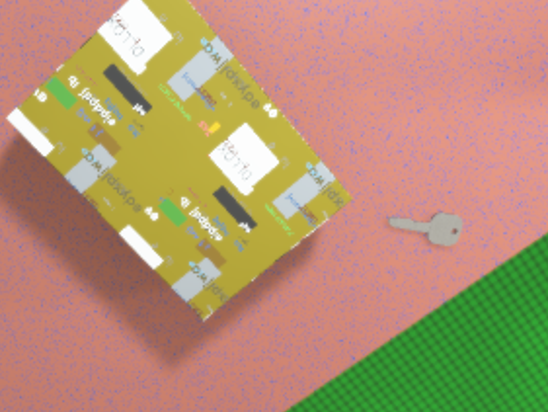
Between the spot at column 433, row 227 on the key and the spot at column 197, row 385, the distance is 0.201 meters.
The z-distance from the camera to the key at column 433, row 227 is 0.454 meters.
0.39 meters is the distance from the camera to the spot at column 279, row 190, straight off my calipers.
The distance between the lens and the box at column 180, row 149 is 0.379 meters.
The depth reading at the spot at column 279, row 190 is 0.39 meters.
